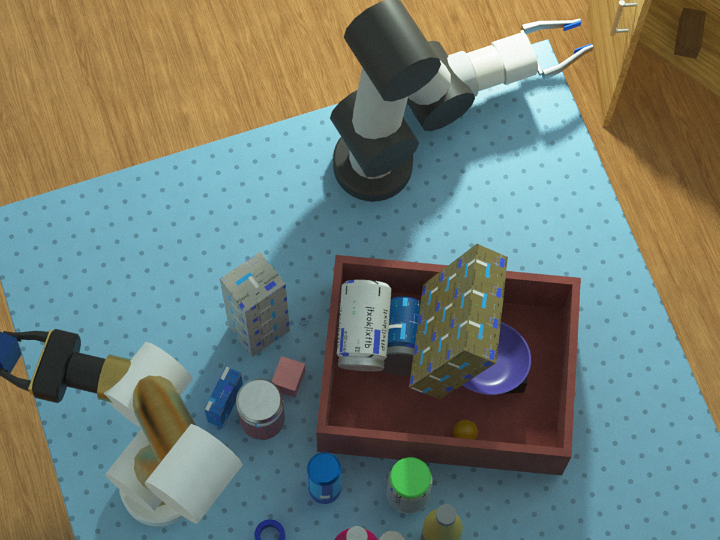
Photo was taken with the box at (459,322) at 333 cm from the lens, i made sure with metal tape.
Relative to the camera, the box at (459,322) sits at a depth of 333 cm.
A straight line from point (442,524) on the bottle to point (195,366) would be 71 cm long.
